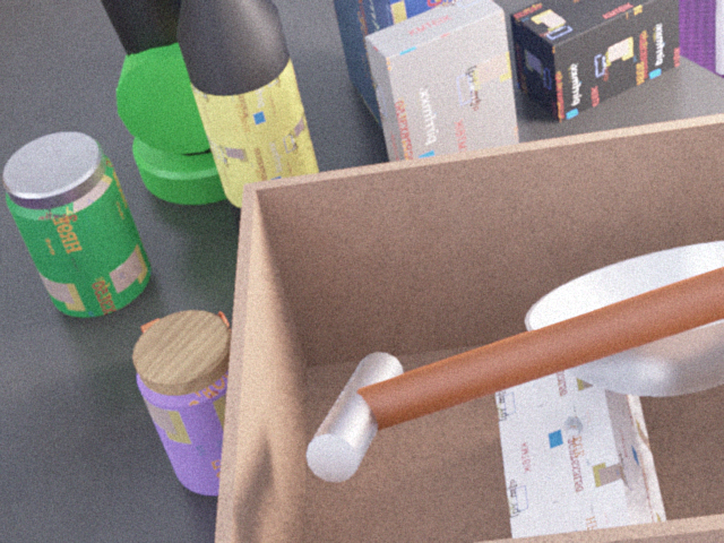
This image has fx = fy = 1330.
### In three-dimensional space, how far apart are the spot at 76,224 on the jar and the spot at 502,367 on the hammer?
Approximately 41 cm

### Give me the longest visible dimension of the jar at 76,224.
Approximately 14 cm

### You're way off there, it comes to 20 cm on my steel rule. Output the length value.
20 cm

